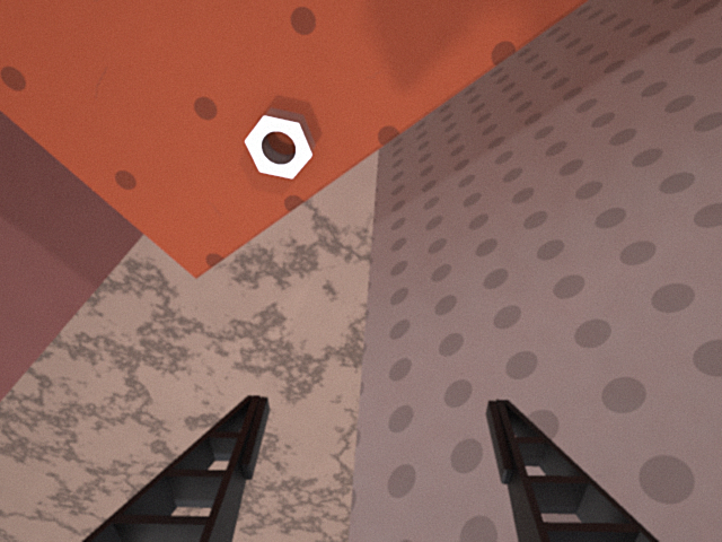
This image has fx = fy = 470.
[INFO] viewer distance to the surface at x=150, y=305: 112.2 centimeters
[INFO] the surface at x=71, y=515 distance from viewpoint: 170.5 centimeters
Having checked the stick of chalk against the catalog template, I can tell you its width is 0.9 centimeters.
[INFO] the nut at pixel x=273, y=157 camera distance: 22.2 centimeters
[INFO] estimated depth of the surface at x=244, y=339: 116.7 centimeters
